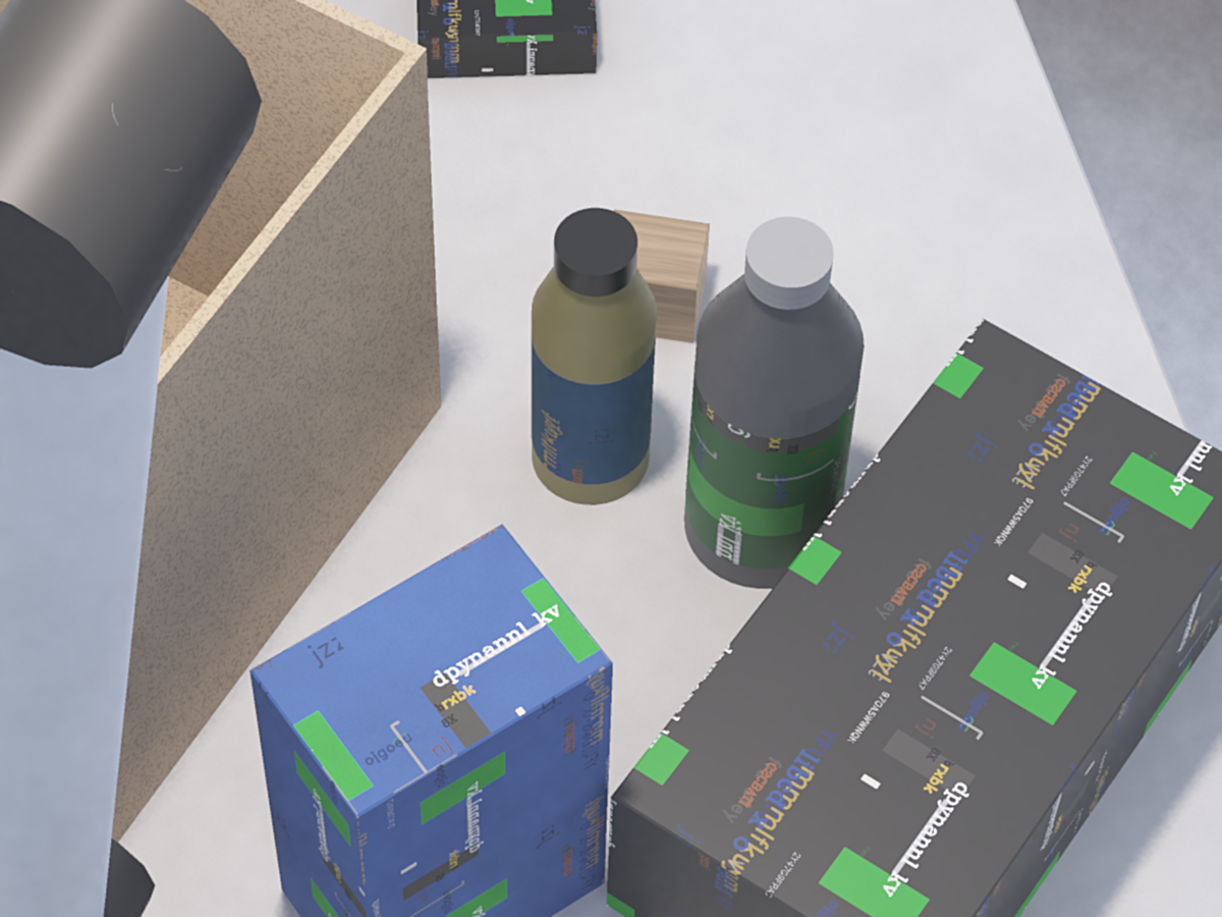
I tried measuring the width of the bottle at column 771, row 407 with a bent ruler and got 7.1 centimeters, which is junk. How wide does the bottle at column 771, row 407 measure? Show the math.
Depth ≈ 121.6 cm
Edges: (693, 391), (854, 413)
Apparent span = sqrt((854 - 693)^2 + (413 - 391)^2) = 162 px
Focal length ≈ 3400 px
Real span = depth * apparent span / focal length = 121.6 * 162 / 3400 = 5.8 cm
